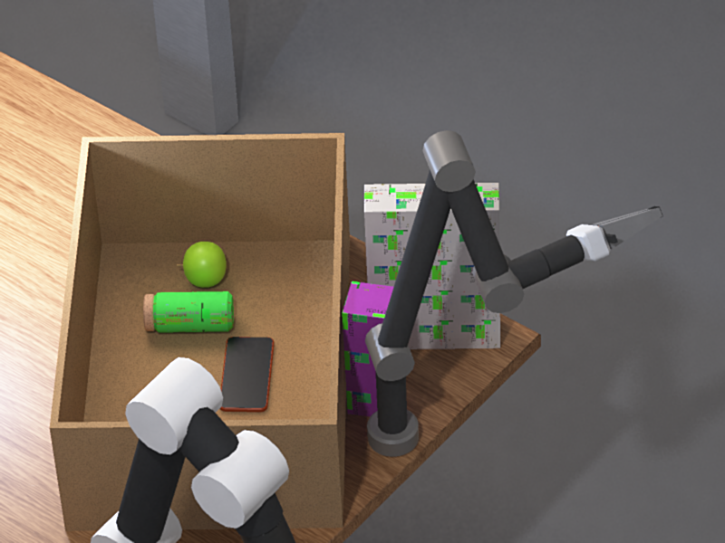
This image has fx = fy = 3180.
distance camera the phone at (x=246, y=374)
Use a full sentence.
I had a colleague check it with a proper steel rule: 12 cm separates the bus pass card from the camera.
Measured from the camera, the phone at (x=246, y=374) is 477 cm away.

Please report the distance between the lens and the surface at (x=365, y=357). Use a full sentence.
Seen from the camera, the surface at (x=365, y=357) lies at a depth of 462 cm.

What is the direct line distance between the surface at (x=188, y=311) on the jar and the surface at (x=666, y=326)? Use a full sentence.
In the real scene, the surface at (x=188, y=311) on the jar and the surface at (x=666, y=326) are separated by 120 cm, point to point.

